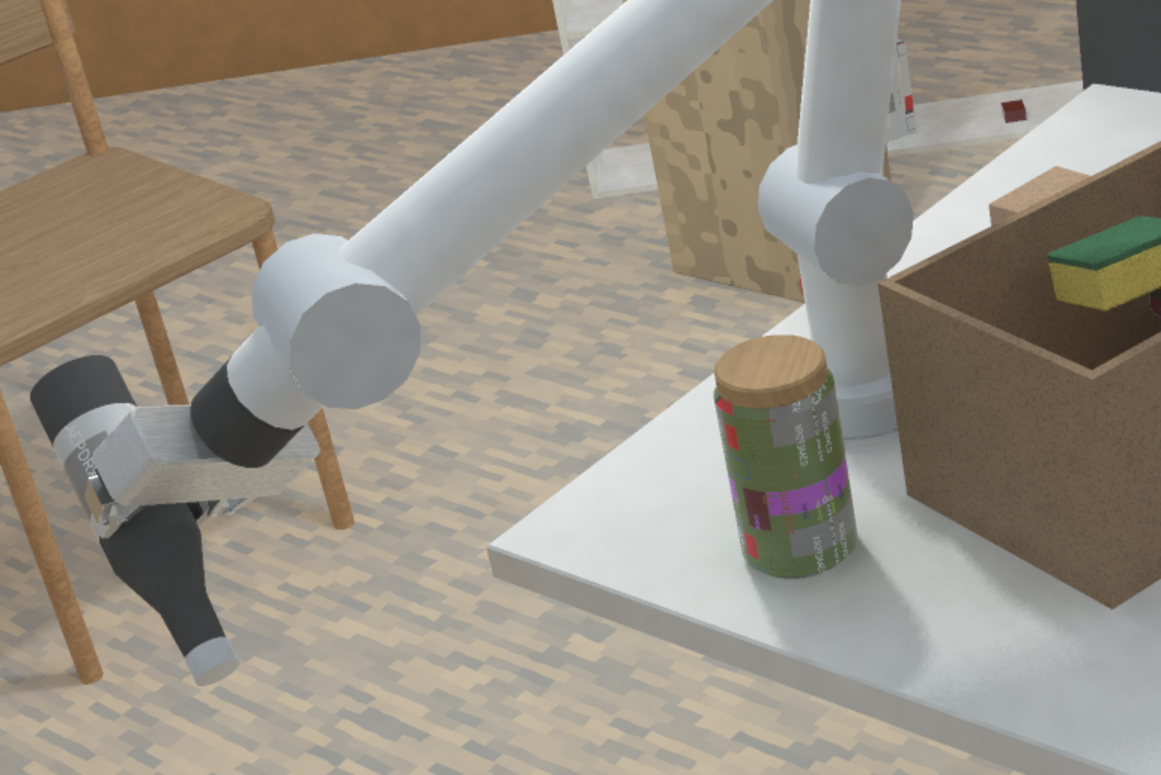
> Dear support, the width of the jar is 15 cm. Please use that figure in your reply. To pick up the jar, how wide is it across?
15 cm
